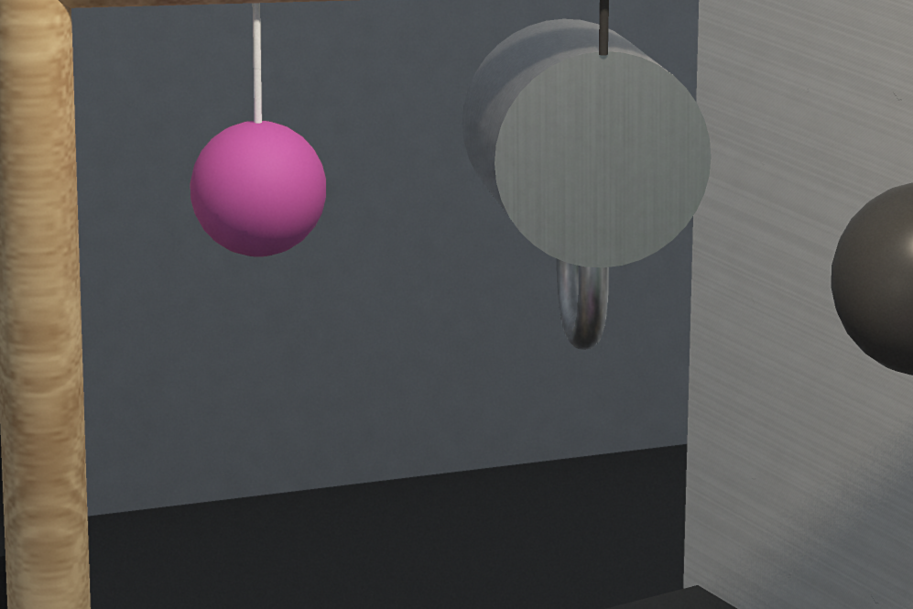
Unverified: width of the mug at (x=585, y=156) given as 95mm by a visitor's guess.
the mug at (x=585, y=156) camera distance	1043mm
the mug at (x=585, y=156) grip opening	70mm
